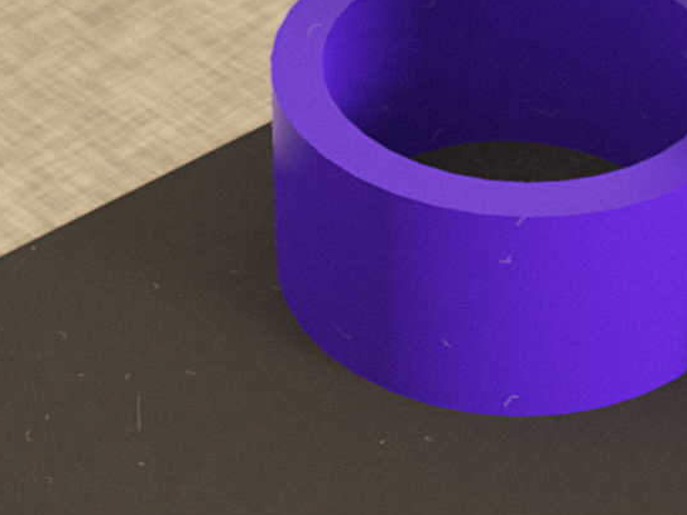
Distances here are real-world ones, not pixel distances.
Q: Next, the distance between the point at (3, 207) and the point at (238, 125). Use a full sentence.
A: The direct distance between the point at (3, 207) and the point at (238, 125) works out to 10.9 cm.
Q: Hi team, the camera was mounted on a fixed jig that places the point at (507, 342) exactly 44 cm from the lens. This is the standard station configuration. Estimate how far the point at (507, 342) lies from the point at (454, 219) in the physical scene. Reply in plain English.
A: Straight-line distance, the point at (454, 219) to the point at (507, 342): 2.9 cm.
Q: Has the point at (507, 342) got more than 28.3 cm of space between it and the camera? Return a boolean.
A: true
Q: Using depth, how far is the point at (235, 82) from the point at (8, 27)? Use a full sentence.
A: The point at (235, 82) and the point at (8, 27) are 10.9 cm apart.
